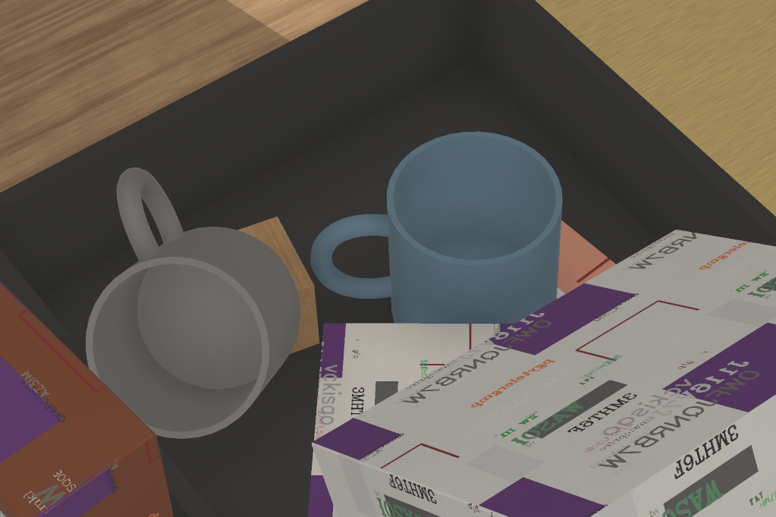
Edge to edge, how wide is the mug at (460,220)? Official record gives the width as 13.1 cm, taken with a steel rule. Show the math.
Real span = 13.1 cm (from the question)
There's nothing to calculate: the width is 13.1 cm.
